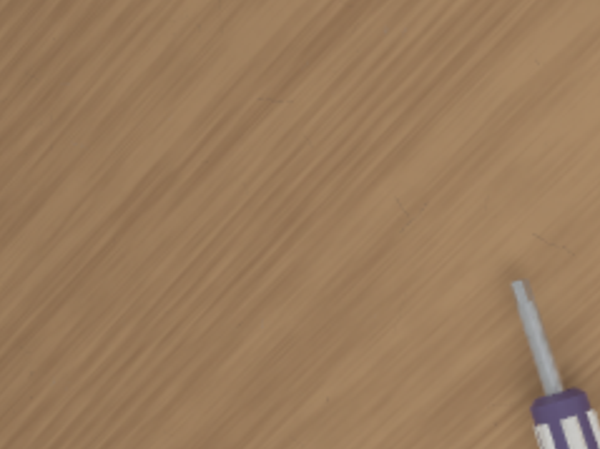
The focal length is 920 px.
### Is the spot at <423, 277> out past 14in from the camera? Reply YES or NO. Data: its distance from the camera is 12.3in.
NO.

